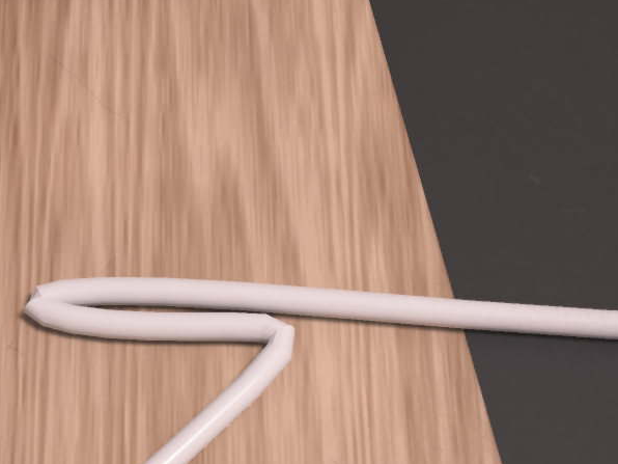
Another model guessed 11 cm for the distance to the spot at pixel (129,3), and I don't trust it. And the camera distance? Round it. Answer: 52 cm
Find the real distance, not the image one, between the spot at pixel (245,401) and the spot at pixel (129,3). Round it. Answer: 12 cm
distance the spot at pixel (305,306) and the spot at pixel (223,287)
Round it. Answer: 2 cm
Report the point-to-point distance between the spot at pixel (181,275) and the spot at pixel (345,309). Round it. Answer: 4 cm
